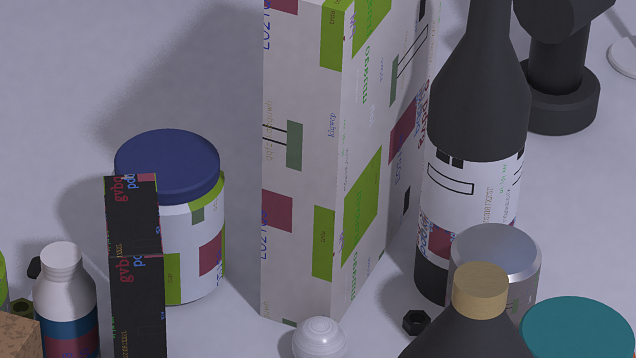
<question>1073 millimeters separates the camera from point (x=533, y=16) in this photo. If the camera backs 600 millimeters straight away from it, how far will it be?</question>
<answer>That comes to 1673 millimeters.</answer>
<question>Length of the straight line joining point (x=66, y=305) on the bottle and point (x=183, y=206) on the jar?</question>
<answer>Straight line: 88 millimeters.</answer>
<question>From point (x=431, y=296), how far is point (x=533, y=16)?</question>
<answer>Straight line: 206 millimeters.</answer>
